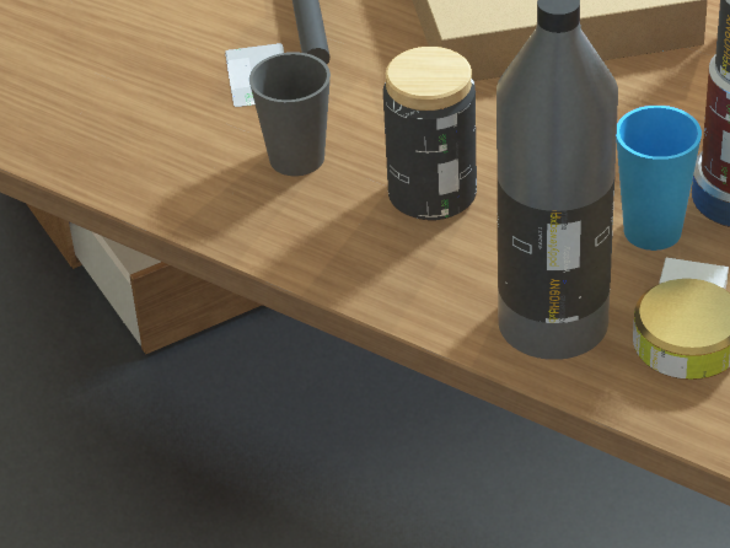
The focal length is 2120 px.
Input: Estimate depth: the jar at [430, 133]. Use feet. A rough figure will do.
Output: 6
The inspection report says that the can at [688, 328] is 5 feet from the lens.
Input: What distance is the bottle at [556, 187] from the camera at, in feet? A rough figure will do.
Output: 5
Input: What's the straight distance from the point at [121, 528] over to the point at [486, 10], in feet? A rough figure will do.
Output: 3
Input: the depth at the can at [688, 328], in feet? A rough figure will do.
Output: 5
